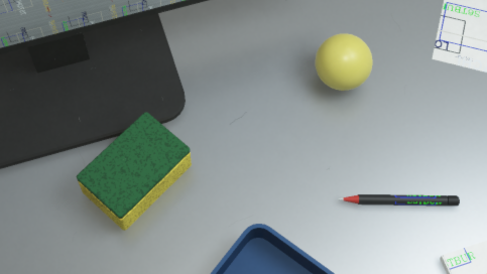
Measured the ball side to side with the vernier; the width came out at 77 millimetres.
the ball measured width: 77 millimetres
